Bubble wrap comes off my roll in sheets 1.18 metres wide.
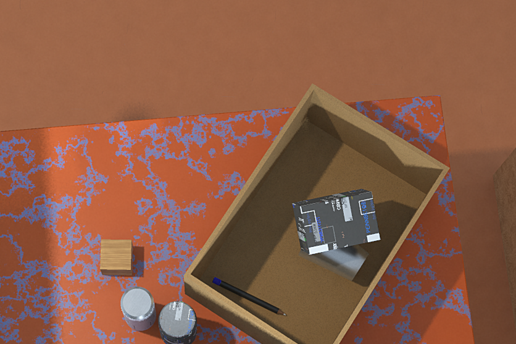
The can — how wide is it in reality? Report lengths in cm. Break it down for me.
Depth ≈ 212.7 cm
Edge pixels: (123, 313), (153, 303)
Apparent size = √((153 - 123)² + (313 - 303)²) = 32 px
Focal length ≈ 1340 px
True size = depth × apparent size / focal length = 212.7 × 32 / 1340 = 5.1 cm
